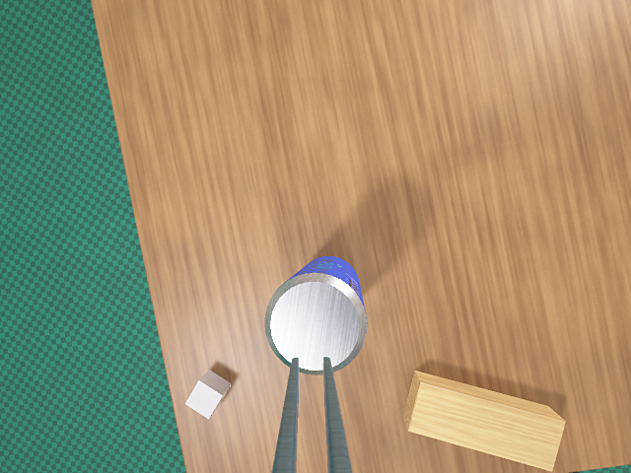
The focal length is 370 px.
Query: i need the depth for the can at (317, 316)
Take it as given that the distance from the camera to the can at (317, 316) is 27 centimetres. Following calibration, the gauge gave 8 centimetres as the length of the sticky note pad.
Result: 27 centimetres
